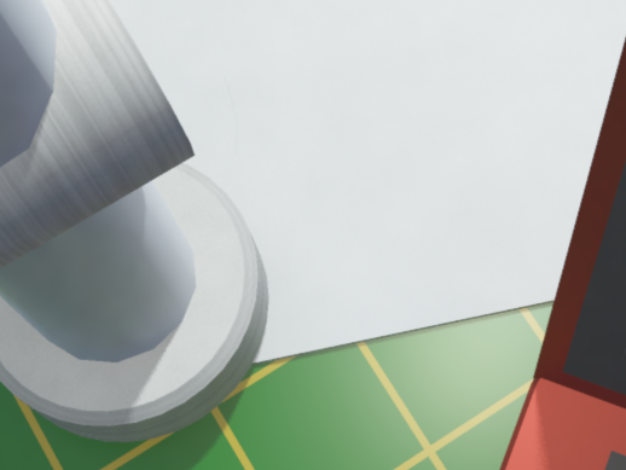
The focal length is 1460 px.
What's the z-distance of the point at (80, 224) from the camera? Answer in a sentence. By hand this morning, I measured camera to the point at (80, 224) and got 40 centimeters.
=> I'll go with the given 40 centimeters.
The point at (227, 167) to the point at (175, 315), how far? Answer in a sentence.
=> It comes to 8.6 centimeters.
